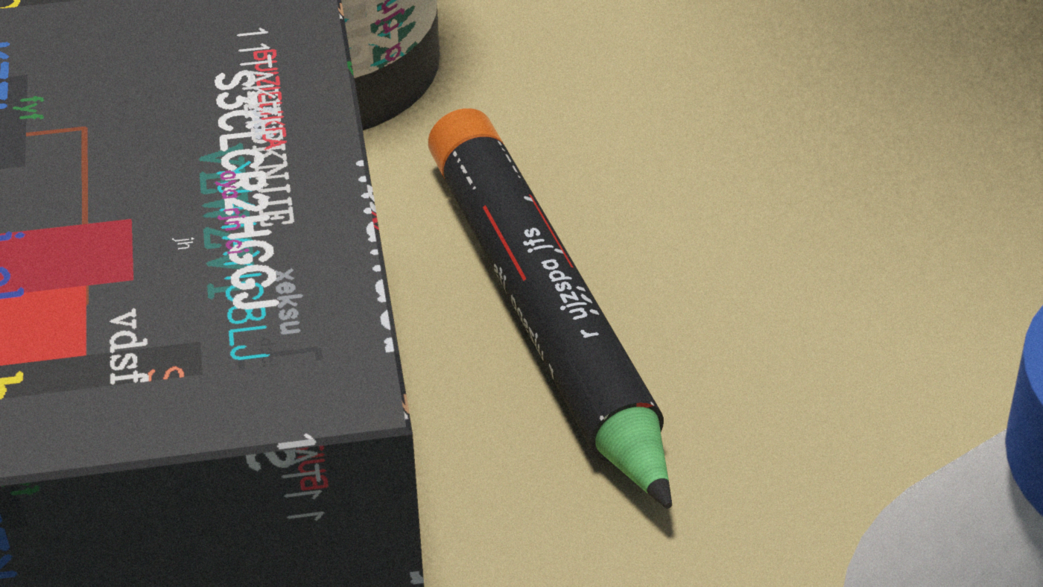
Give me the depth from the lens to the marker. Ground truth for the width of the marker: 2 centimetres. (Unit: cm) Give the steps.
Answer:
Actual span = 2.0 cm, as given
Edges: (526, 329), (590, 292)
Apparent span = √((590 - 526)² + (329 - 292)²) = 74 px
Focal length ≈ 2060 px
Depth = focal length × actual span / apparent span = 2060 × 2.0 / 74 = 55.7 cm
